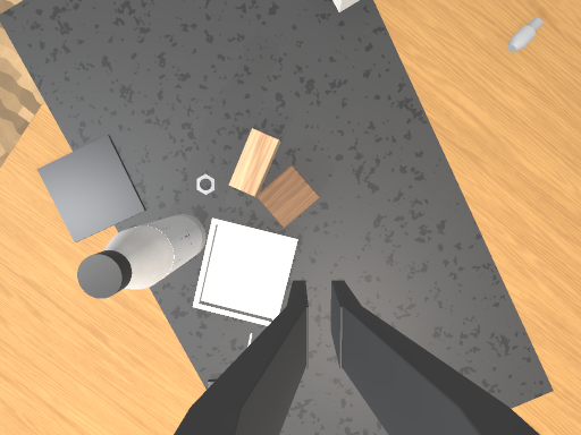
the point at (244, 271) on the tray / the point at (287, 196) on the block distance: 10.1cm
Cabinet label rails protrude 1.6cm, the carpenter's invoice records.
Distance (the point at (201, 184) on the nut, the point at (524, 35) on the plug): 35.2cm
